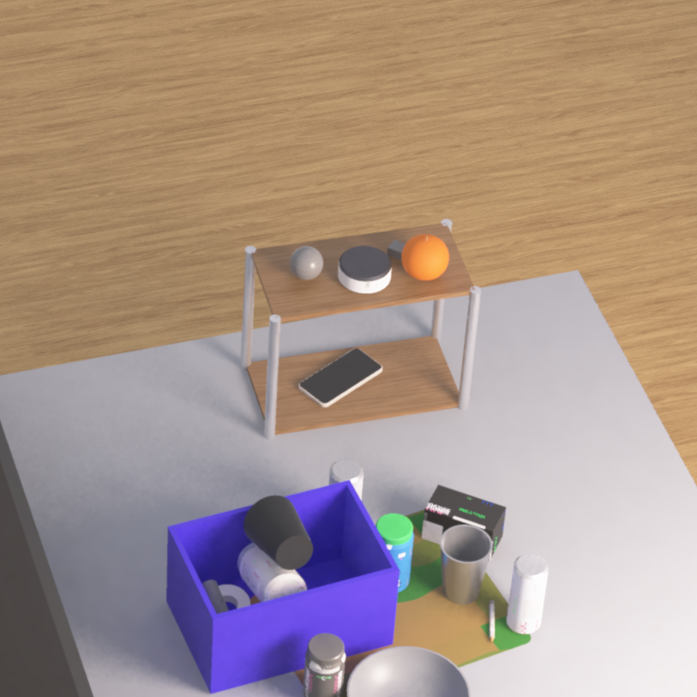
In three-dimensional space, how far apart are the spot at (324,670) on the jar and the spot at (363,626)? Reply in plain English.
The distance is about 13 centimeters.

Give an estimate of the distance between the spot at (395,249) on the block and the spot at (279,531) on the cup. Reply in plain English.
I'd say 59 centimeters.

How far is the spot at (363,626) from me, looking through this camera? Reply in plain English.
Roughly 482 centimeters from the viewpoint.

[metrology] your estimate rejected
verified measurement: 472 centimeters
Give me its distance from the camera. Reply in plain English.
I'll go with the given 472 centimeters.

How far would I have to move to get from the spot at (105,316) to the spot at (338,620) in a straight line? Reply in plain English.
168 centimeters

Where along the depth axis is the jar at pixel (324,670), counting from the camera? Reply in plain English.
That's 462 centimeters.

